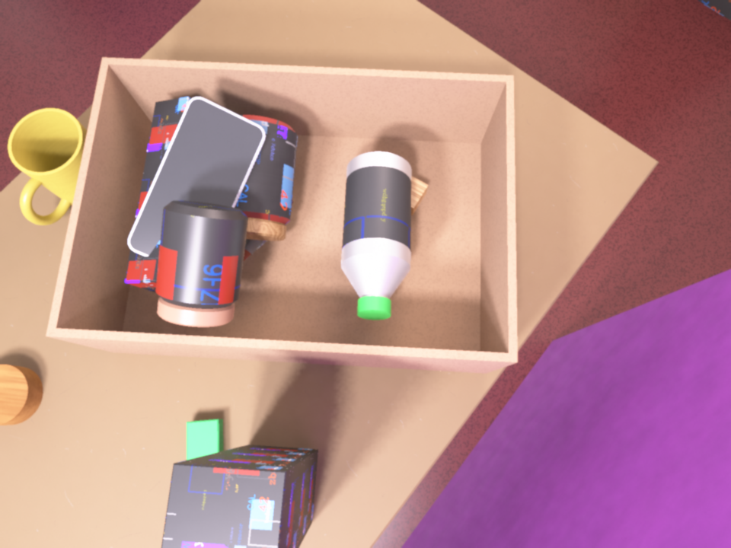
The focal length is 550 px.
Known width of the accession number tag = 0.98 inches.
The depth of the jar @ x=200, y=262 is 16.6 inches.
